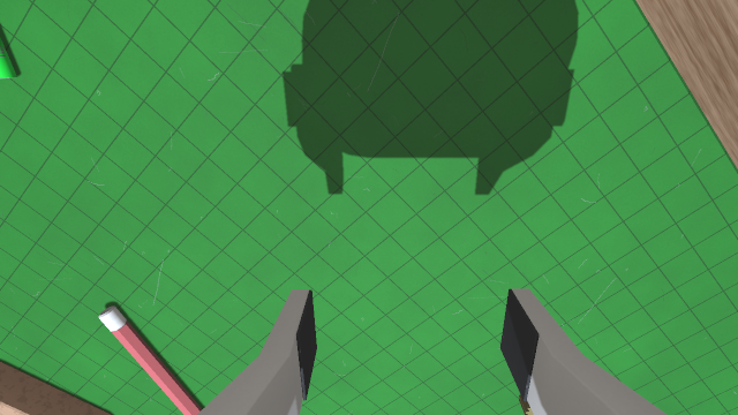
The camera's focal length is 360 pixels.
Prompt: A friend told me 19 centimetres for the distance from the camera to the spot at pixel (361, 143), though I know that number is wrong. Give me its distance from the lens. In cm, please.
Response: 16.9 centimetres

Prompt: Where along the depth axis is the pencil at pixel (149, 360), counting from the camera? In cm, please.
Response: 21.8 centimetres

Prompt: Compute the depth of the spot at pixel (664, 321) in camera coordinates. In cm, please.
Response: 20.2 centimetres

